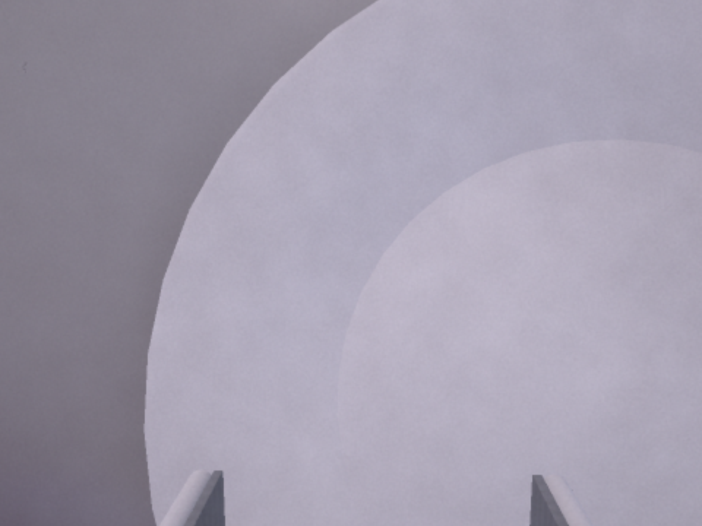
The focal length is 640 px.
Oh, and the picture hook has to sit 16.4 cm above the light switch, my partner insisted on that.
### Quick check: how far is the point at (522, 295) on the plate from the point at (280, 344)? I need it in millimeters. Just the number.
72

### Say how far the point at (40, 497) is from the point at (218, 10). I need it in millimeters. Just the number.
175

